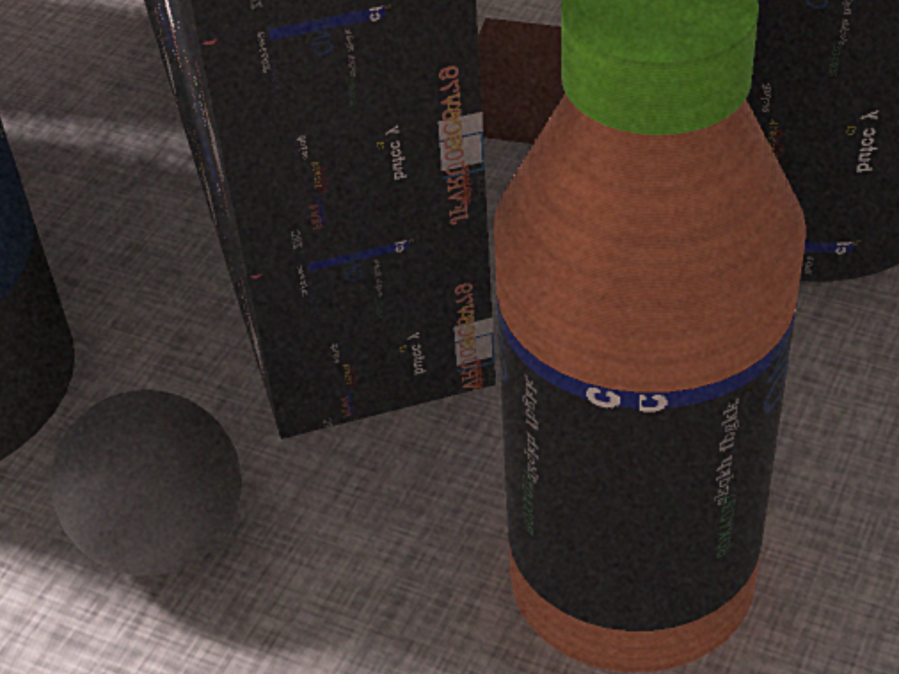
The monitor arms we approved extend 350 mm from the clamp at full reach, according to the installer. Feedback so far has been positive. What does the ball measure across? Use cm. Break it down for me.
Distance from the camera ~ 33.2 cm
Edges: (52, 482), (240, 482)
Size in the image = 240 - 52 = 188 px
Focal length ~ 1590 px
Actual size = distance from the camera * size in the image / focal length = 33.2 * 188 / 1590 = 3.9 cm
